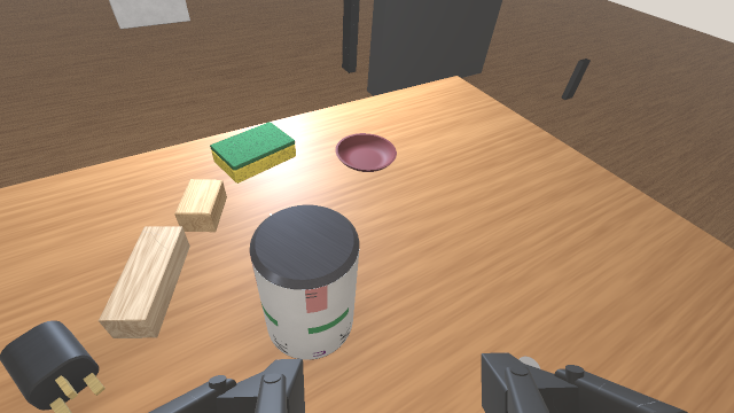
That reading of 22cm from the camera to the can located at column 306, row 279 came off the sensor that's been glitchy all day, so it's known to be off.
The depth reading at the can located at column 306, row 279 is 23.2cm.
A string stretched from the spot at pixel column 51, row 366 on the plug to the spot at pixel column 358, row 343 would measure 21.6cm.
